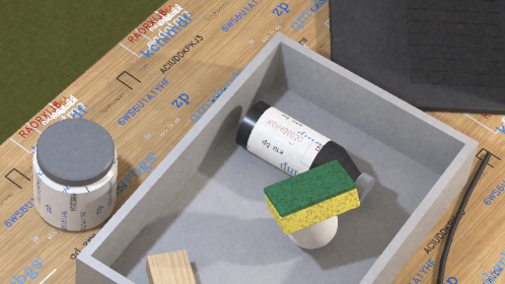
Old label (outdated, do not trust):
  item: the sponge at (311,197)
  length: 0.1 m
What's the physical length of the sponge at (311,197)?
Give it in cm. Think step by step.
Depth ≈ 189.5 cm
Edges: (271, 212), (352, 180)
Size in pixels = √((352 - 271)² + (212 - 180)²) = 87 px
Focal length ≈ 1830 px
True size = depth · size in pixels / focal length = 189.5 · 87 / 1830 = 9.0 cm
